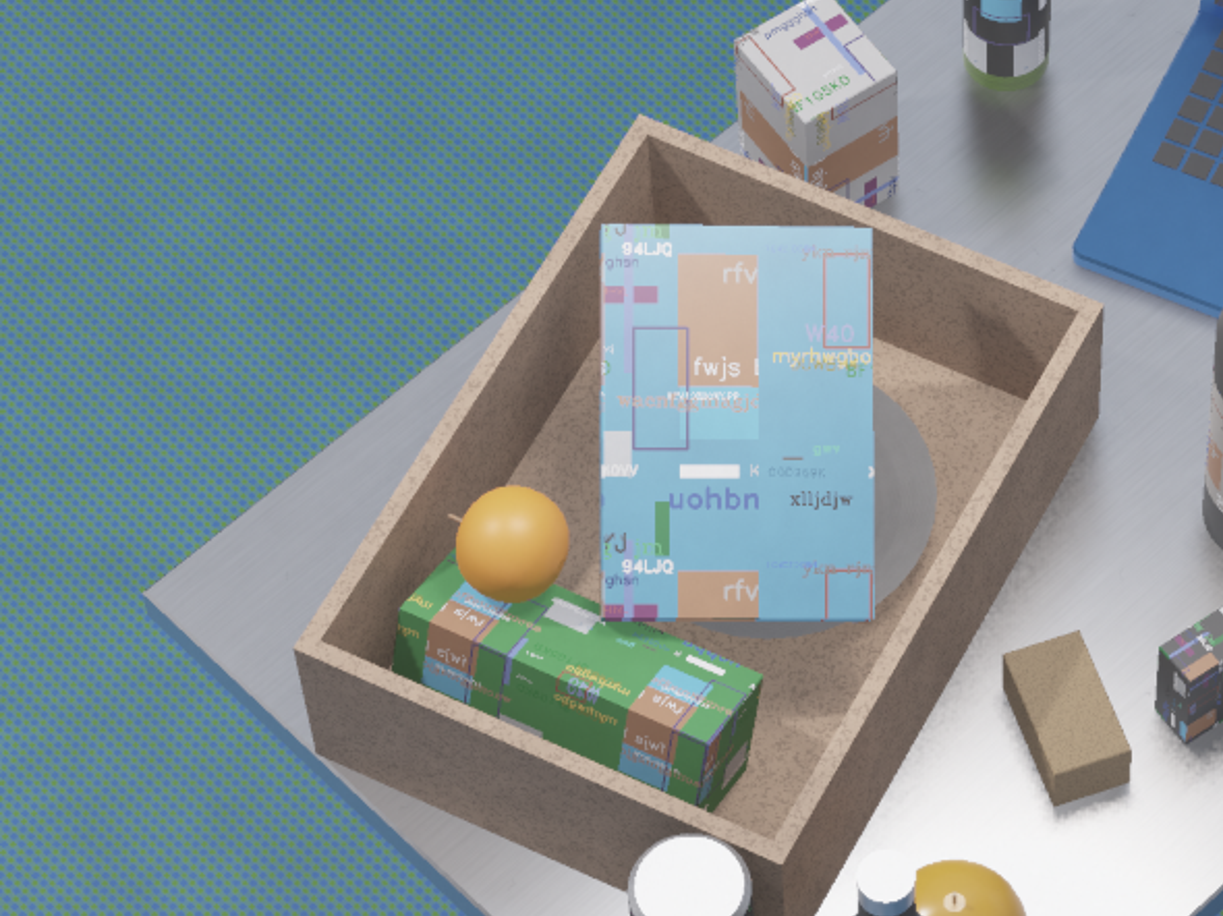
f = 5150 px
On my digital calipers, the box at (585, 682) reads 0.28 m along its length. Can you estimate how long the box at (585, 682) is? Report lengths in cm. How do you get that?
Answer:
Actual size = 28.0 cm (given)
There's nothing to calculate: the length is 28.0 cm.
